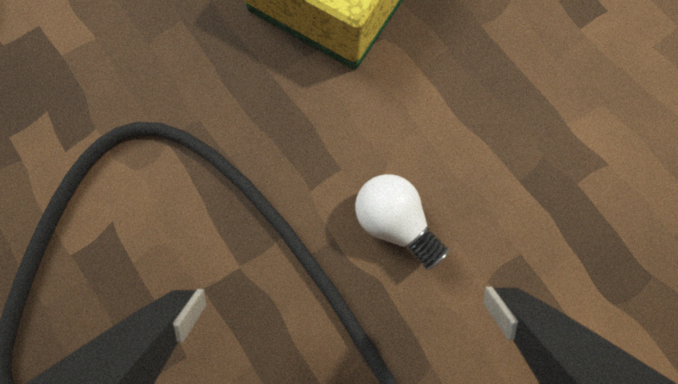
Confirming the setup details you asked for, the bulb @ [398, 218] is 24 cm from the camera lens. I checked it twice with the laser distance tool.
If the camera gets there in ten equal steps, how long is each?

Going by the figure you gave, it's 2.4 cm.

